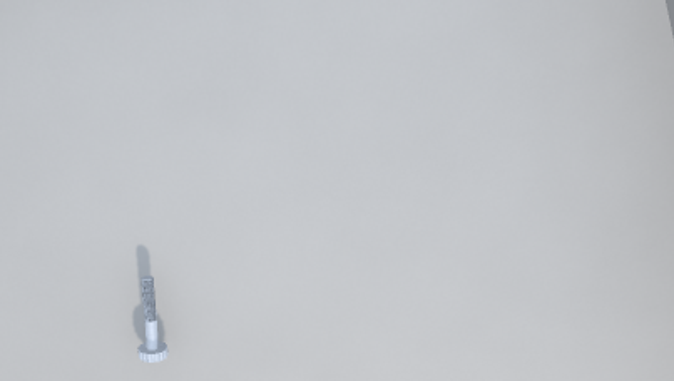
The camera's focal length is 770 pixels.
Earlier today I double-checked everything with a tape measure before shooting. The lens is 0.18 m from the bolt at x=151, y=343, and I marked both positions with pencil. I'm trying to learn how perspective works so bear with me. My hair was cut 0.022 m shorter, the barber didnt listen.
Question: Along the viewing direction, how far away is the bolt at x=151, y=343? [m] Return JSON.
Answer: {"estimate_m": 0.18}

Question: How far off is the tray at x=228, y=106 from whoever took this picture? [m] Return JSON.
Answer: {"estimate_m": 0.171}

